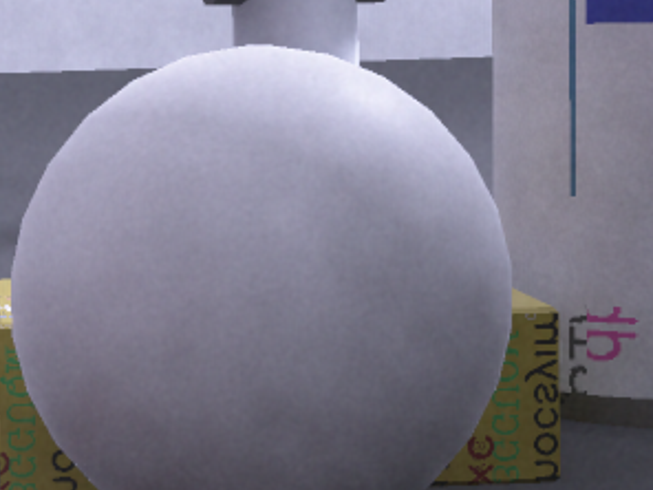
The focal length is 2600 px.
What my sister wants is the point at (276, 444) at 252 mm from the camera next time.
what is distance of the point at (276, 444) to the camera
318 mm
